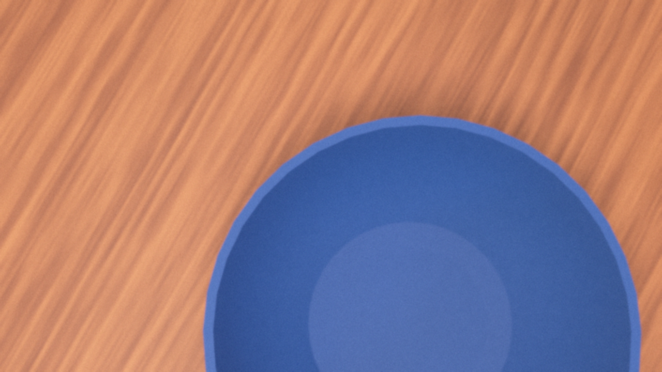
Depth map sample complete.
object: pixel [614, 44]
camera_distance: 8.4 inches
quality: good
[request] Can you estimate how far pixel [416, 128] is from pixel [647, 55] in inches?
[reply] 2.9 inches
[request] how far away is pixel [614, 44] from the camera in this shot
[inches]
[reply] 8.4 inches
